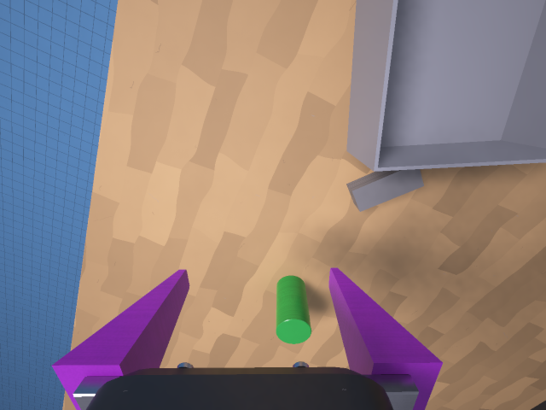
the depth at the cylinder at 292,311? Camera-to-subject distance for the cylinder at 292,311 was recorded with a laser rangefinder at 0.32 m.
0.32 m

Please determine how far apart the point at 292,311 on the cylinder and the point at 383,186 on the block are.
0.202 m

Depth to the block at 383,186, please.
0.292 m

